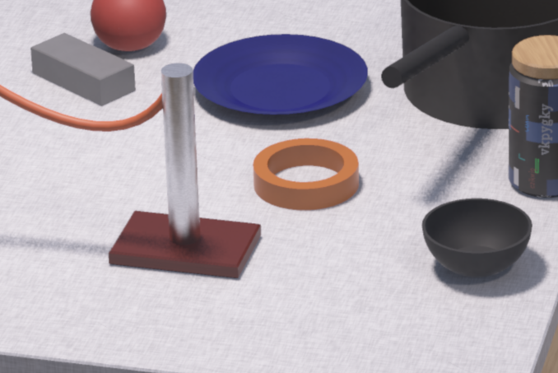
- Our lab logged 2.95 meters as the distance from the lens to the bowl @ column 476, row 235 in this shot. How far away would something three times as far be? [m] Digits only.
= 8.85
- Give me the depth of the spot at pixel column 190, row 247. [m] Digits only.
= 2.94
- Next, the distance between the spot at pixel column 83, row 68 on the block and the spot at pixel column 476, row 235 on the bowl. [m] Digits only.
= 0.51
